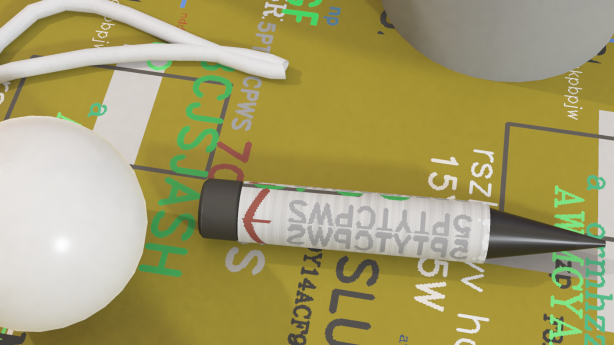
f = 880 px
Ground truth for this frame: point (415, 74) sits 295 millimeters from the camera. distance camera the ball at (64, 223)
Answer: 210 millimeters.
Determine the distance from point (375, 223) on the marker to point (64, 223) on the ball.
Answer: I get 85 millimeters.
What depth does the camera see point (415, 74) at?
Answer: Depth: 295 millimeters.
